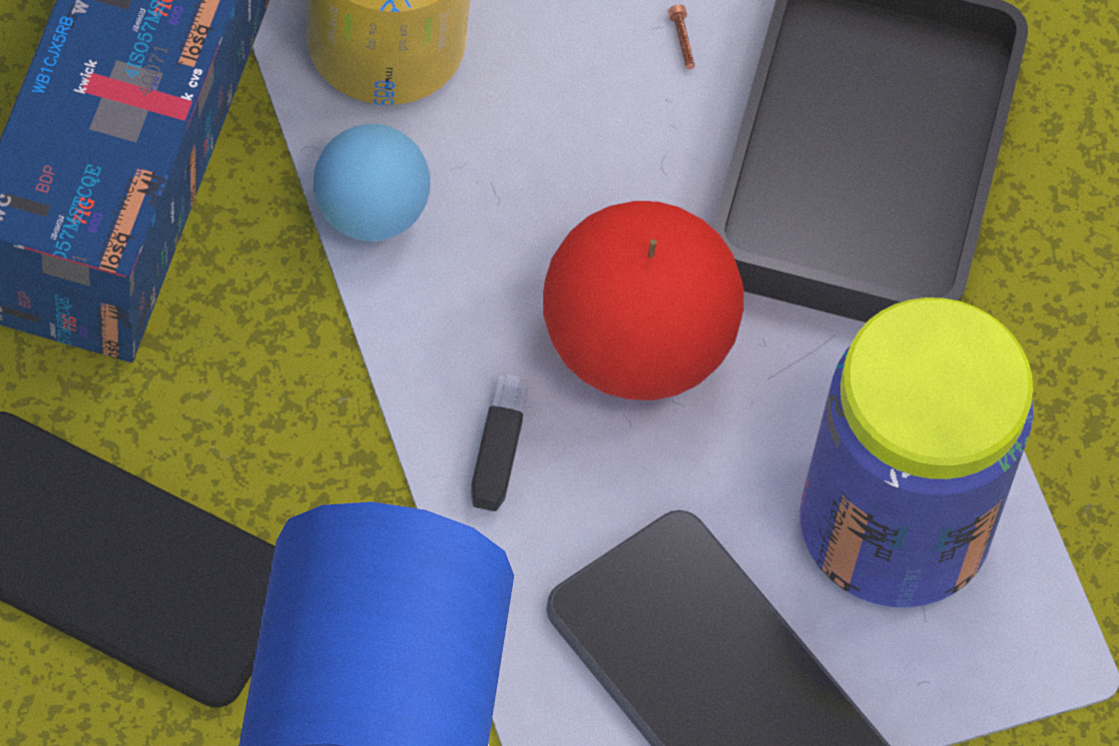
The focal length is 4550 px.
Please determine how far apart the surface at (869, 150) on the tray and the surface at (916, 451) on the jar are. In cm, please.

23

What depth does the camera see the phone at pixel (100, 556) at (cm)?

173

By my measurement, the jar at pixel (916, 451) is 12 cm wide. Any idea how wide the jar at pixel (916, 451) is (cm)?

12

